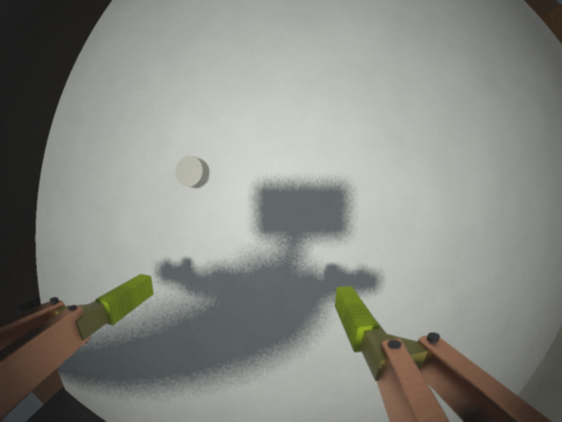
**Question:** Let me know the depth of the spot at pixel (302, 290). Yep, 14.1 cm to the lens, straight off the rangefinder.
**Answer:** 14.1 cm

